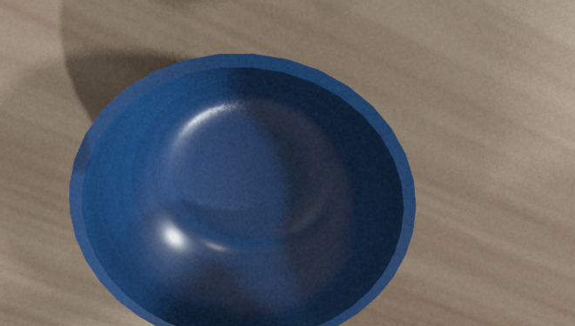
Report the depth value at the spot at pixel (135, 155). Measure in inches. 5.7 inches
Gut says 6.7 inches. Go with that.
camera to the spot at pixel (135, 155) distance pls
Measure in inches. 5.7 inches
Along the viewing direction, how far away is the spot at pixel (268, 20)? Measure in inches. 5.5 inches
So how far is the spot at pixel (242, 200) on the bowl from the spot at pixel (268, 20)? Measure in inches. 2 inches
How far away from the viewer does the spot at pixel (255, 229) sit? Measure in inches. 6.5 inches
